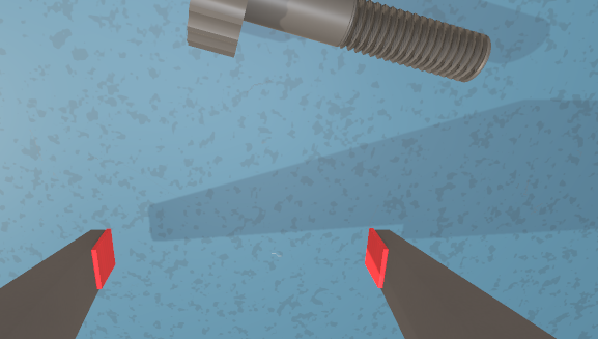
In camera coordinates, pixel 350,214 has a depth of 17 centimeters.
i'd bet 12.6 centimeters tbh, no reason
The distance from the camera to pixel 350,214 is 17 centimeters.
